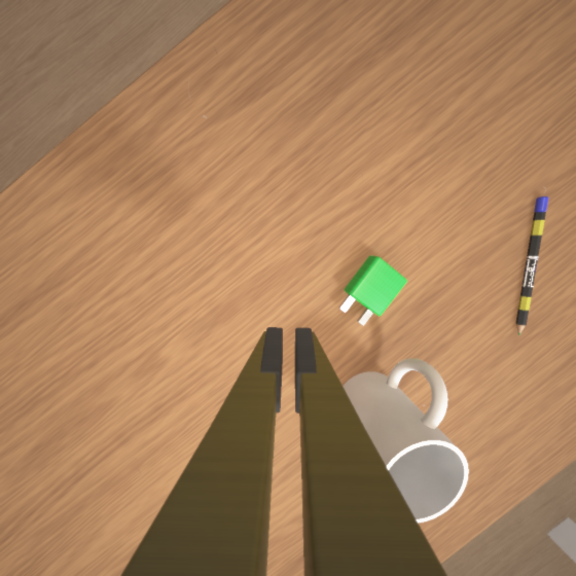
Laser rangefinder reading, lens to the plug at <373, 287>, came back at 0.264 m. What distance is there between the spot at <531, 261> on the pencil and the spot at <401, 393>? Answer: 0.224 m
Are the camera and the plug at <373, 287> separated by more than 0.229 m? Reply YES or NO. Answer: YES
